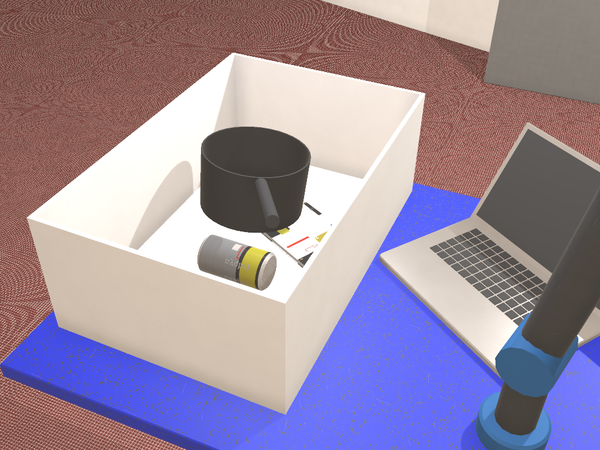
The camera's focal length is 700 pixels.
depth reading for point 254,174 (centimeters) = 140.6
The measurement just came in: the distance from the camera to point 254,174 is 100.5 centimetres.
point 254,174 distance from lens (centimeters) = 100.5
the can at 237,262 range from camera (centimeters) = 82.4
